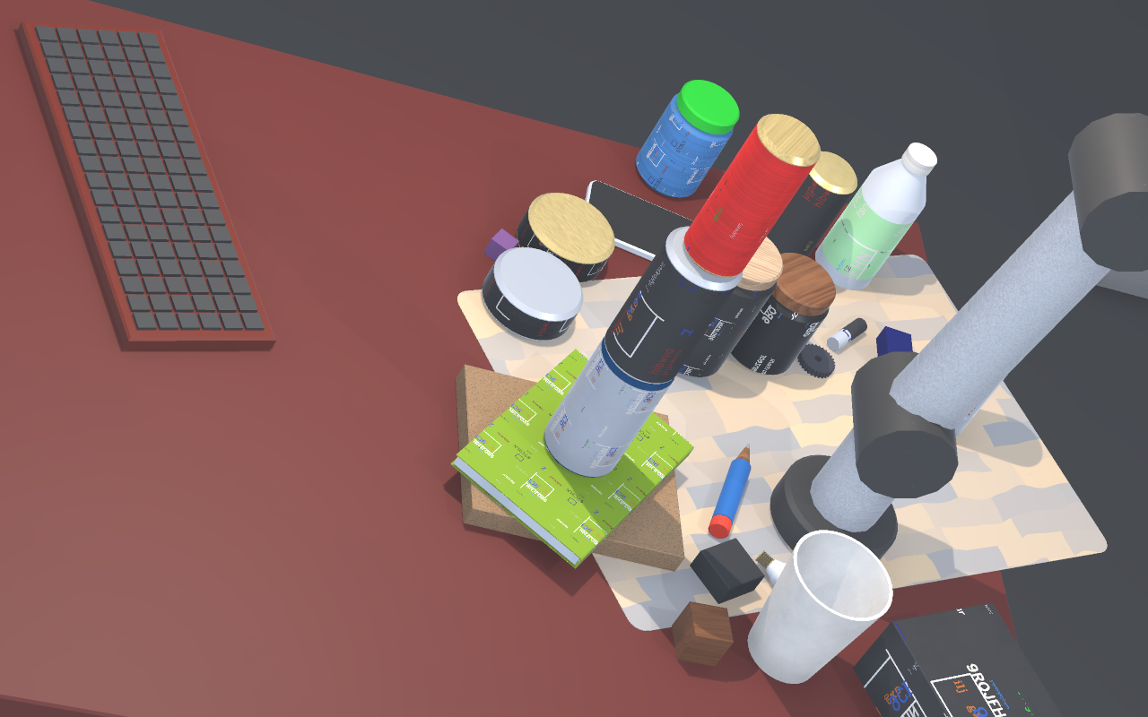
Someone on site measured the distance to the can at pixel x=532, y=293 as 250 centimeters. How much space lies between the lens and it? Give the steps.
Distance ≈ 250.0 cm, as given
So the depth is 250.0 cm.
